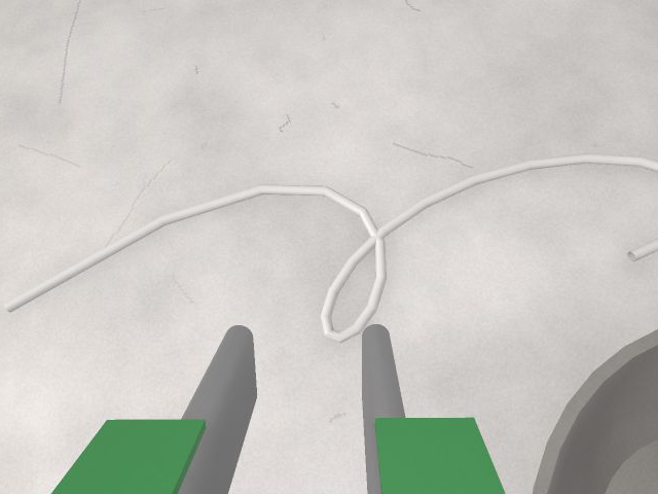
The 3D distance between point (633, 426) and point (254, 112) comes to 16 cm.
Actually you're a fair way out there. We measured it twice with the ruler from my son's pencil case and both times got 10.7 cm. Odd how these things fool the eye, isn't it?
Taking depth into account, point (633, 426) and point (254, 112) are 10.7 cm apart.
